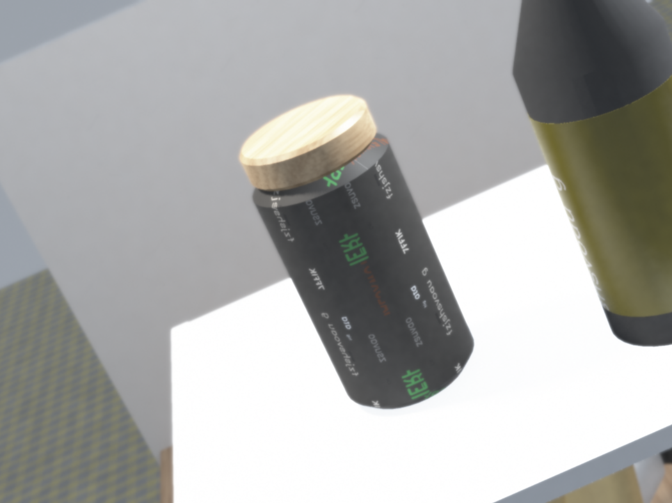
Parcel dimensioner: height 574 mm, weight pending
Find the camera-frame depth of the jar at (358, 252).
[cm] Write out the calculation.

True size ≈ 5.9 cm
Edge pixels: (294, 286), (423, 223)
Size in pixels = √((423 - 294)² + (286 - 223)²) = 144 px
Focal length ≈ 1420 px
Distance from the camera = focal length · true size / size in pixels = 1420 · 5.9 / 144 = 58.2 cm
